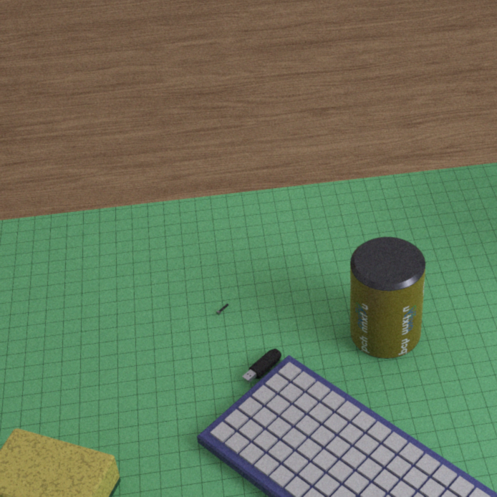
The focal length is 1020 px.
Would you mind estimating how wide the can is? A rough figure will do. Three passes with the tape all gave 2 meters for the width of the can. That 2 meters doesn't fit this picture. I'd estimate 0.07 meters.
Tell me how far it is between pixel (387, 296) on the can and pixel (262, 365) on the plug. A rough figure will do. Just about 0.15 meters.
